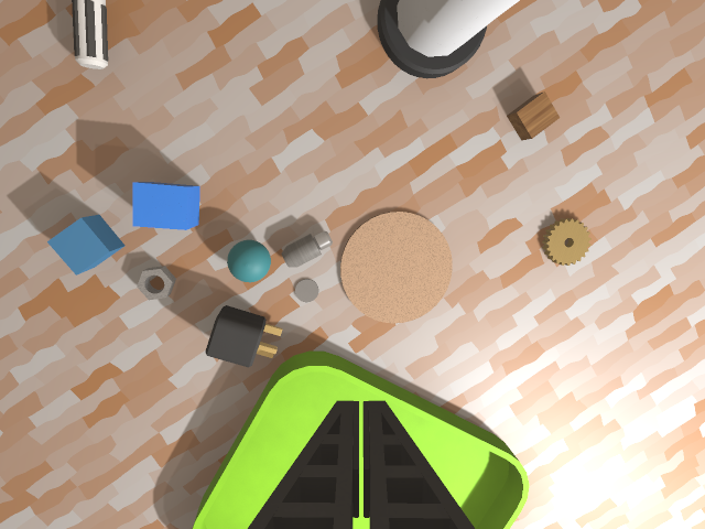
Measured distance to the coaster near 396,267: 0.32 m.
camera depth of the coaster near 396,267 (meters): 0.32
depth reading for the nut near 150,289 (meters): 0.302
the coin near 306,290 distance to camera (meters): 0.318
